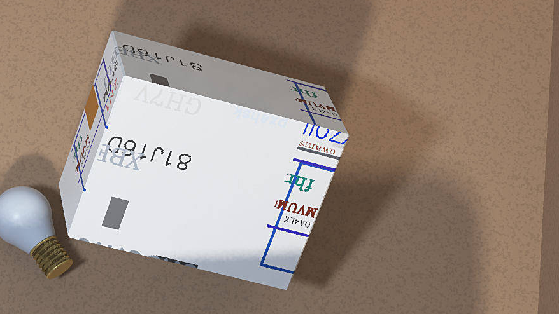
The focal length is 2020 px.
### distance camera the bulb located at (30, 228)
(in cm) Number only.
87.6

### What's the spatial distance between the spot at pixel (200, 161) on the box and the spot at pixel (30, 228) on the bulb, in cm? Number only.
9.2

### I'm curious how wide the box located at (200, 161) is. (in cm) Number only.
10.9

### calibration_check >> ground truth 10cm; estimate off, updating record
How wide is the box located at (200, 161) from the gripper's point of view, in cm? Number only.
10

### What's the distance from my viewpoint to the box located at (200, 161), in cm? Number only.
76.1

